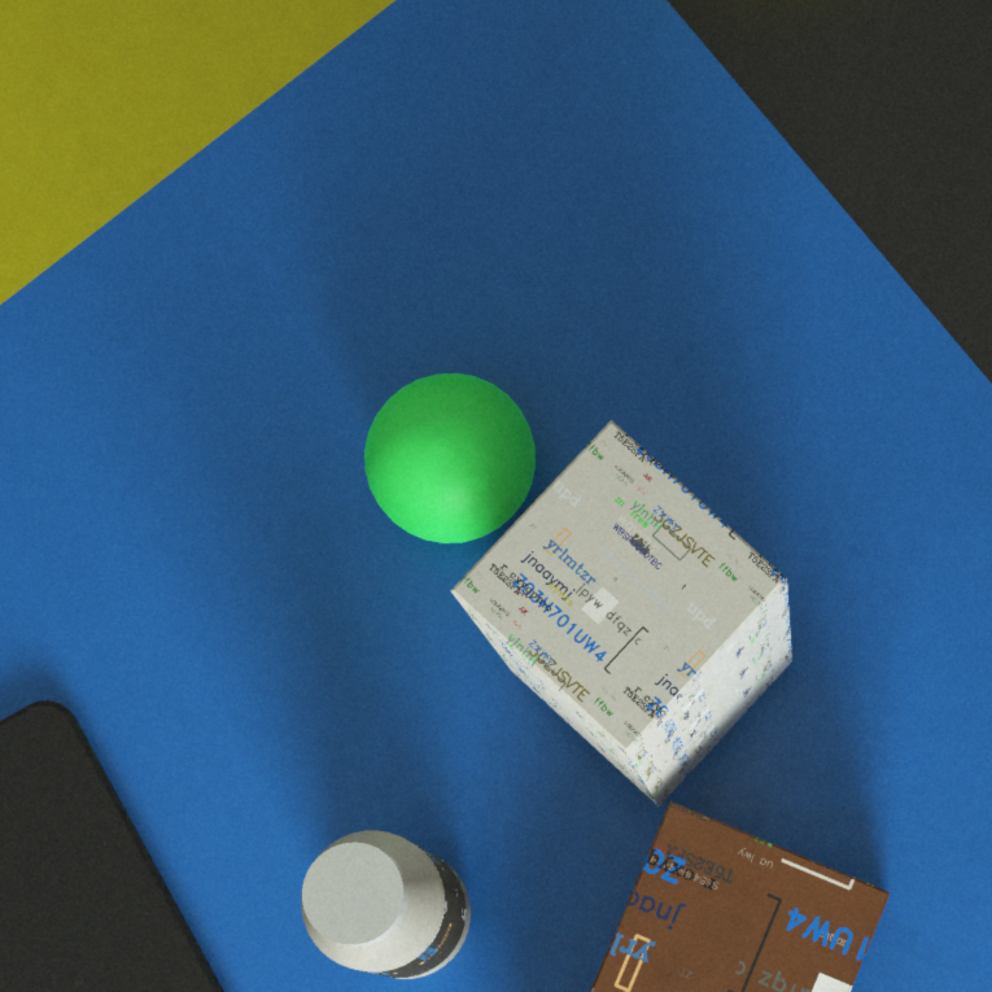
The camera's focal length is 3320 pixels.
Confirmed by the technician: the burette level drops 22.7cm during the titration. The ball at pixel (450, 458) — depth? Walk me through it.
Actual size ≈ 5.6 cm
Edge pixels: (365, 458), (534, 458)
Apparent size = 534 - 365 = 169 px
Depth = focal length * actual size / apparent size = 3320 * 5.6 / 169 = 110.0 cm
